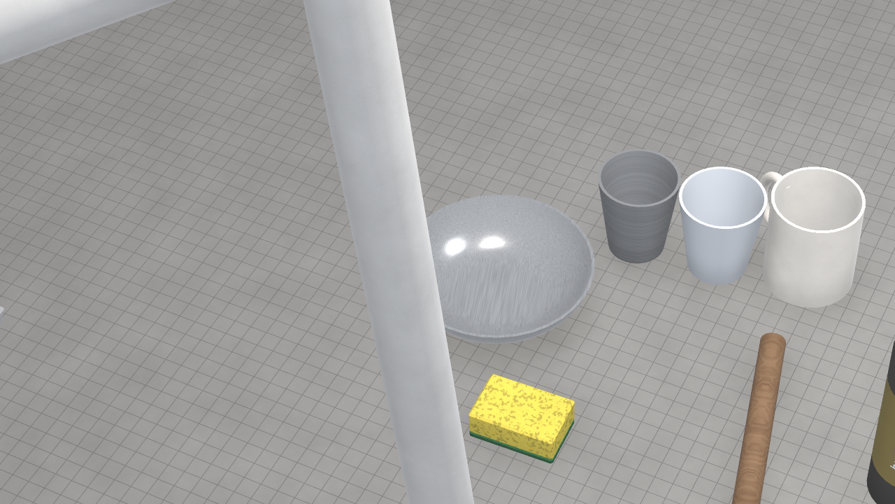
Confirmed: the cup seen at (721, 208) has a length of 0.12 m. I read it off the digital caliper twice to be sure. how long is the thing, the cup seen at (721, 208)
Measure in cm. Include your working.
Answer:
Actual span = 12.0 cm (your figure)
So the length is 12.0 cm.
